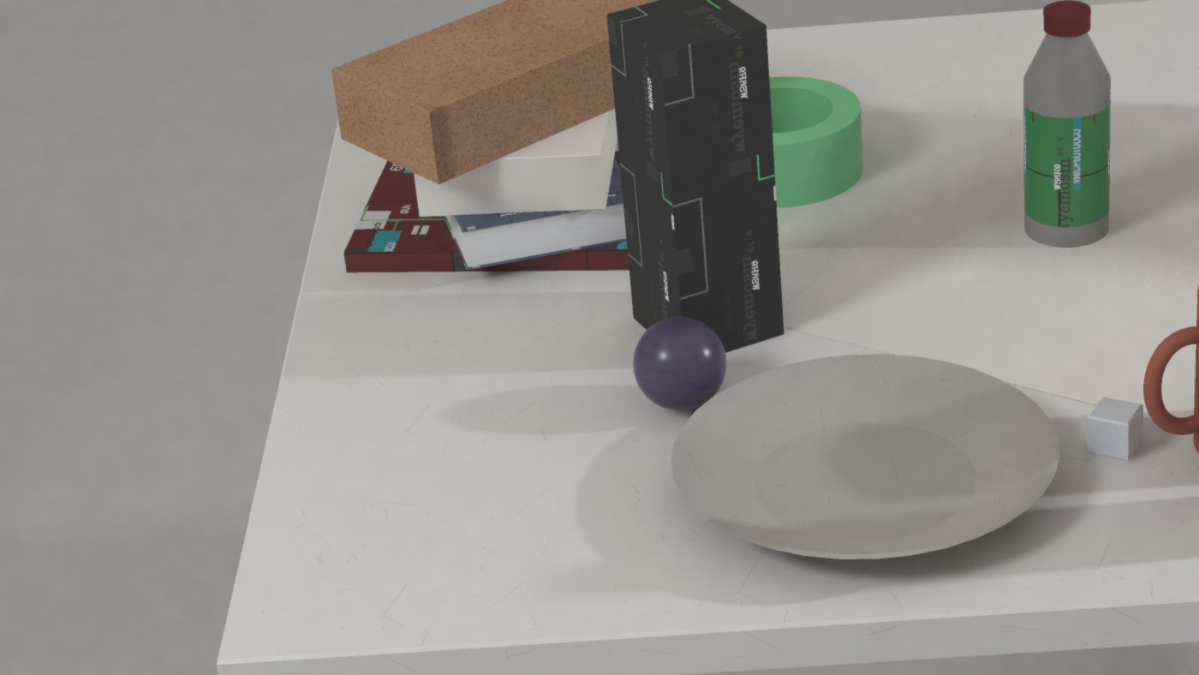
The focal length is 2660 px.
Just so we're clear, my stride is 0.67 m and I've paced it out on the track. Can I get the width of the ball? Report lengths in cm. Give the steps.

Depth ≈ 159.1 cm
Opposite edges: (646, 330), (712, 396)
Apparent size = √((712 − 646)² + (396 − 330)²) = 93 px
Physical size = depth × apparent size ÷ focal length = 159.1 × 93 ÷ 2660 = 5.6 cm
